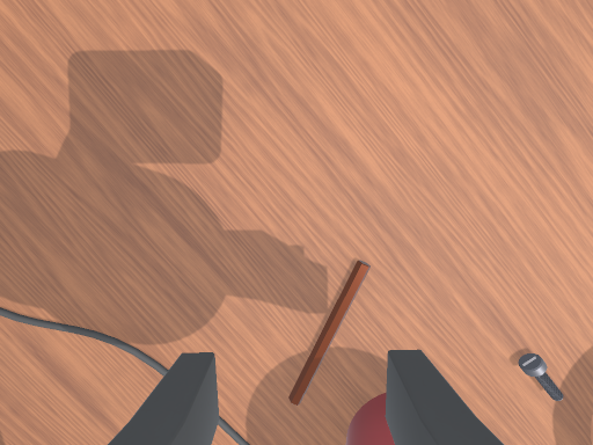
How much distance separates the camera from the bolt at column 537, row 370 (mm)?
129 mm
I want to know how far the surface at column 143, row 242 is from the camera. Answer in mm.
137 mm
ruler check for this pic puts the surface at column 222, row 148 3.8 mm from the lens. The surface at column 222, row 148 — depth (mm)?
Roughly 129 mm. The 3.8 mm figure must have the wrong number or unit.
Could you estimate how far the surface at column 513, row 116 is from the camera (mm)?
122 mm
